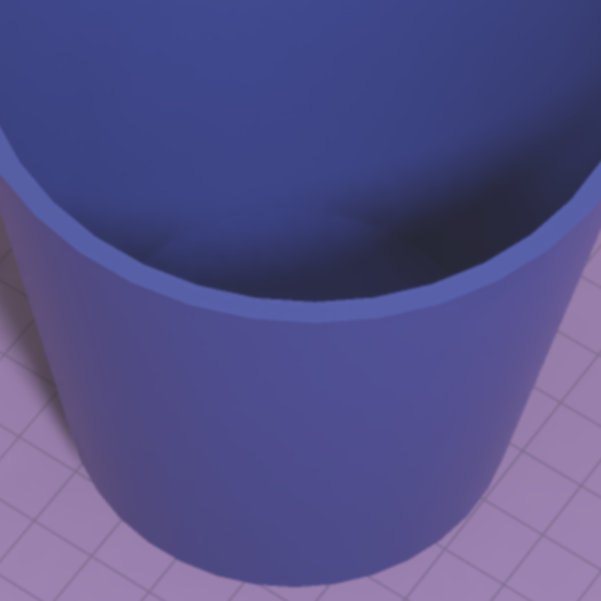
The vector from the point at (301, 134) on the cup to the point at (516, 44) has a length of 2 in.
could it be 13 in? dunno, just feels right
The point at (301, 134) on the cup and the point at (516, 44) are 2 in apart.
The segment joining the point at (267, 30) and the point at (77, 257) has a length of 3 in.
